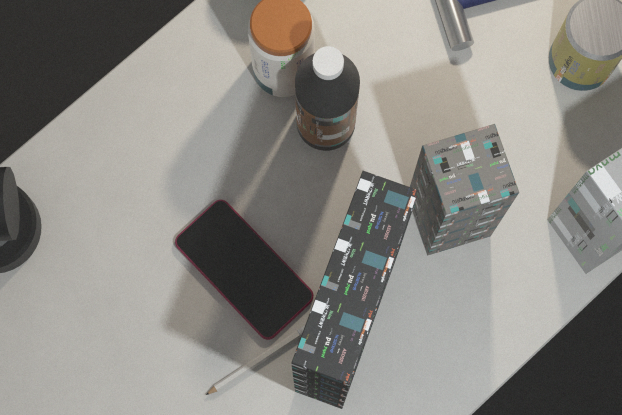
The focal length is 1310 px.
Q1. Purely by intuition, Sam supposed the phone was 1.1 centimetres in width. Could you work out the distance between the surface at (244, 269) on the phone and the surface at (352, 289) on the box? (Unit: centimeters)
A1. Approx. 30.1 centimetres.

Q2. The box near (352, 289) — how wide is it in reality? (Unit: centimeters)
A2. Approx. 5.4 centimetres.

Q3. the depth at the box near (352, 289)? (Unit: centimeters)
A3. Approx. 114.1 centimetres.

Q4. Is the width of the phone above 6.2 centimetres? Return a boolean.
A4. True

